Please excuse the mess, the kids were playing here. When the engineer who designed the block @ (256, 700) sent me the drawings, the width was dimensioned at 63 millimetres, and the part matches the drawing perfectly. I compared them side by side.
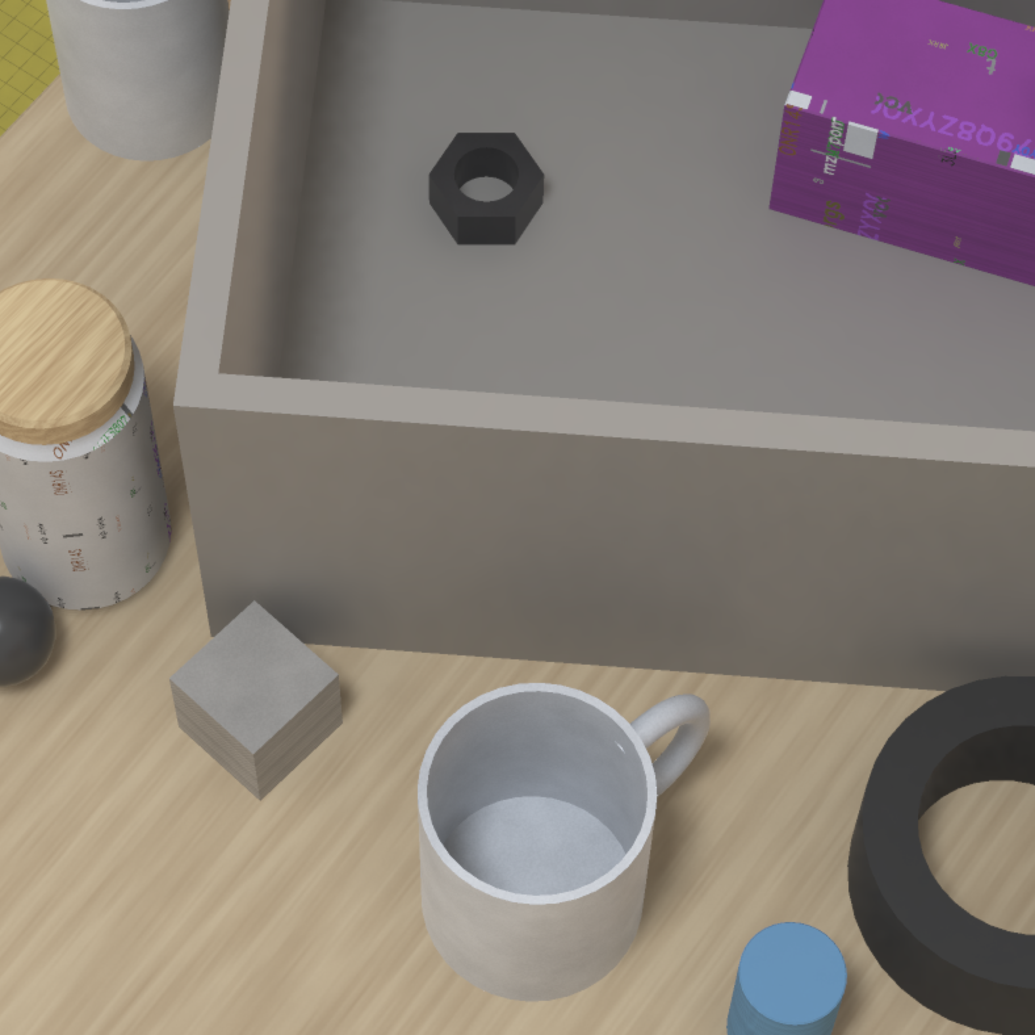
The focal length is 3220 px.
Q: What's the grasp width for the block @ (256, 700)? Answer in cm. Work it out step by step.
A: True span ~ 6.3 cm, as given
No estimate is needed, so the answer is 6.3 cm.
